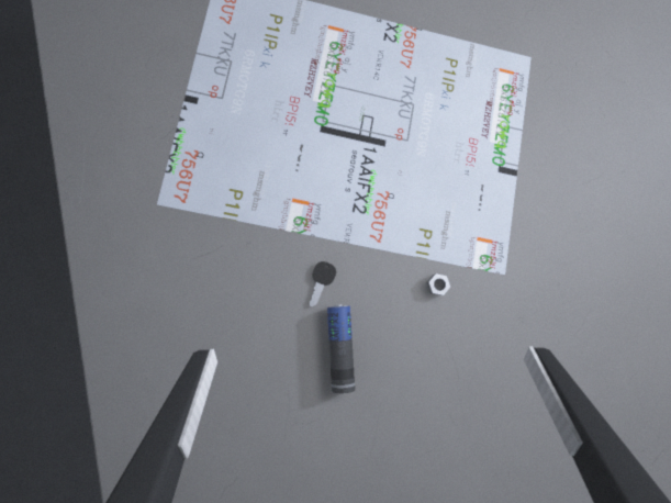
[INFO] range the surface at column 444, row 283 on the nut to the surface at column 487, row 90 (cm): 19
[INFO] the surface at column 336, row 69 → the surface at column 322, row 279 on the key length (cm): 19
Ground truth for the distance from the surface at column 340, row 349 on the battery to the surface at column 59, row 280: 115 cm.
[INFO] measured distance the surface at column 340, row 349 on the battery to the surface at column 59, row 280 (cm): 115
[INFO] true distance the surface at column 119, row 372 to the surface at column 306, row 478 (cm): 16
